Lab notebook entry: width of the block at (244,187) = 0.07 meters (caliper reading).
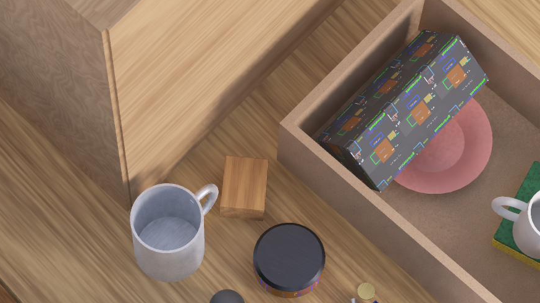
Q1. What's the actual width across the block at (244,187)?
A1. 0.07 meters

